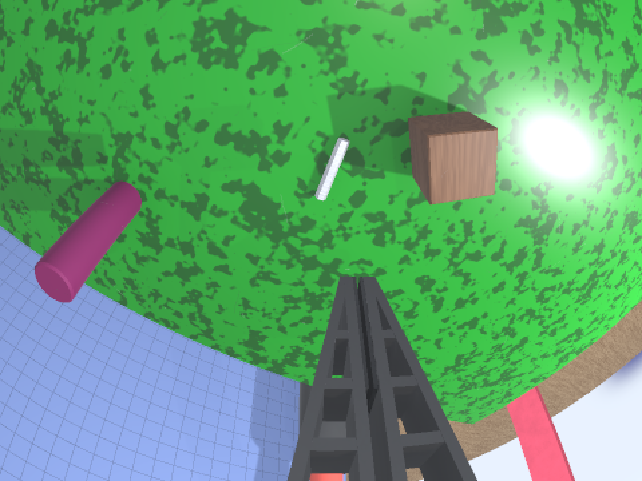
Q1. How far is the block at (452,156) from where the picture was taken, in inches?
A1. 5

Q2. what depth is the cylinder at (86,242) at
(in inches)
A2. 4.9

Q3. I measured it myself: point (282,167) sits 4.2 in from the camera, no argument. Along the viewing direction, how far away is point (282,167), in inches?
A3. 4.2

